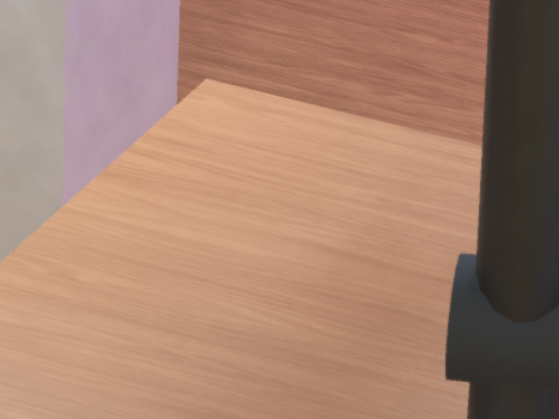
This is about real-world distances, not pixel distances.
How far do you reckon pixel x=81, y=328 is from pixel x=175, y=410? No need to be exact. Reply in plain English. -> Estimated: 0.1 m.
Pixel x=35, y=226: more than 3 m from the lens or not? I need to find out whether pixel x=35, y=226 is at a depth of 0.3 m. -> Yes.
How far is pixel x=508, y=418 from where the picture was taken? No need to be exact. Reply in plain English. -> Looks like 2.3 m.
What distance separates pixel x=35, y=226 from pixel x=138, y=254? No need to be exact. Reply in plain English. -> Straight line: 1.8 m.
